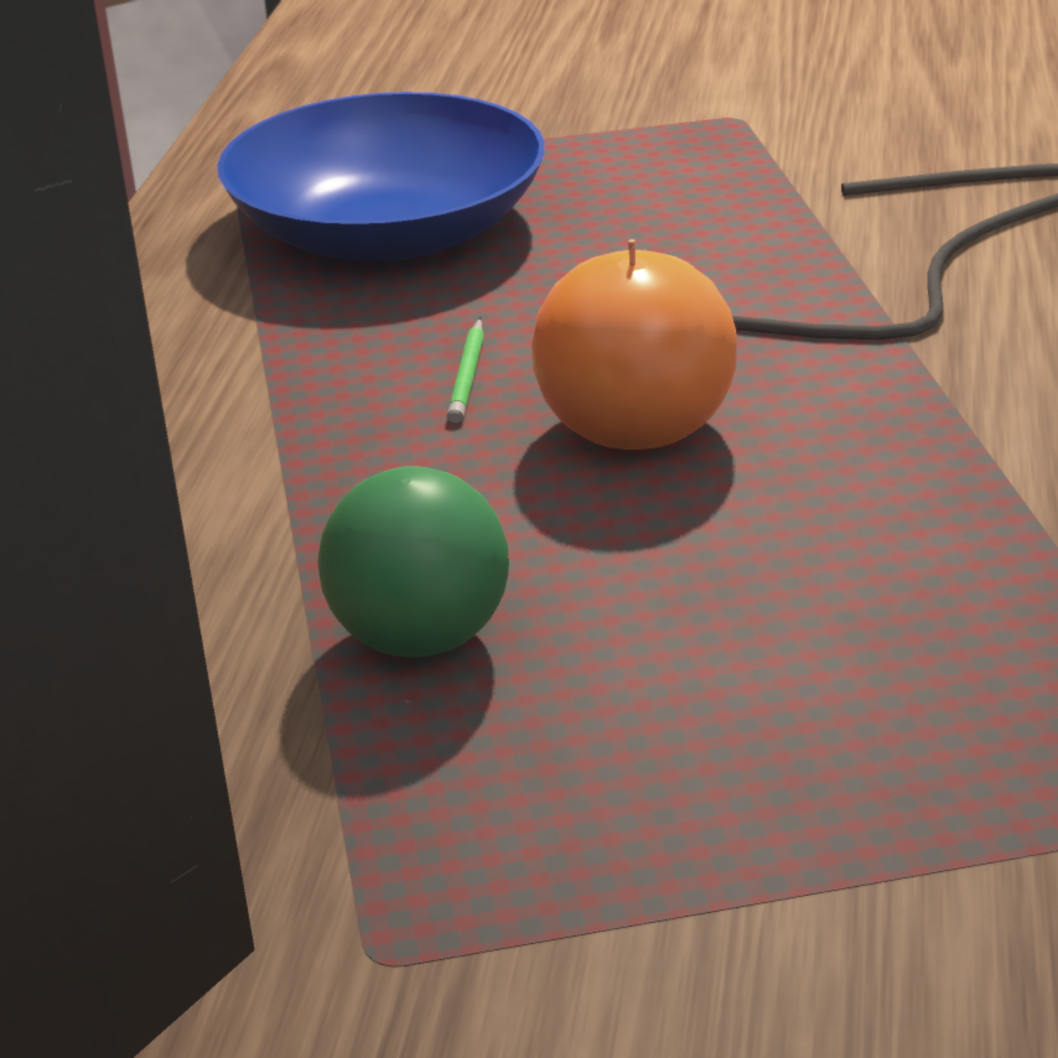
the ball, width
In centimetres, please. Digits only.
6.5
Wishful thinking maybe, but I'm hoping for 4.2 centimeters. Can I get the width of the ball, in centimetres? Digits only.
6.5
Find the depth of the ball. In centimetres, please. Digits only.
68.8
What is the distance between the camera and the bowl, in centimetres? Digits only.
106.5
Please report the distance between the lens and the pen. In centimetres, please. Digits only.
88.6
